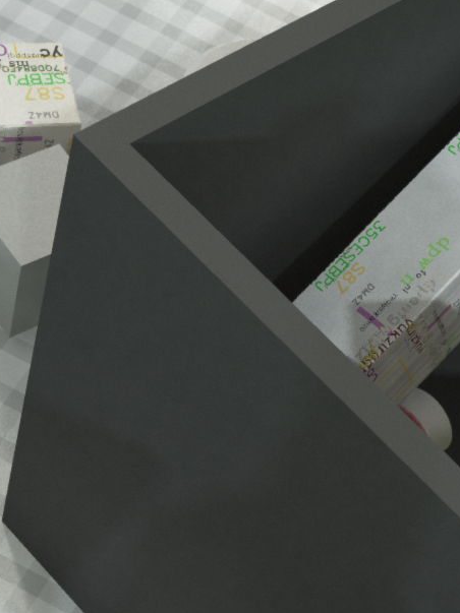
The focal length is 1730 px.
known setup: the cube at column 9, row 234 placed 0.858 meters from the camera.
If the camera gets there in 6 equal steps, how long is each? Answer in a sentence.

That comes to 0.143 meters.

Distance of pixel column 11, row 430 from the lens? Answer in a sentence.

The camera is 0.86 meters from pixel column 11, row 430.

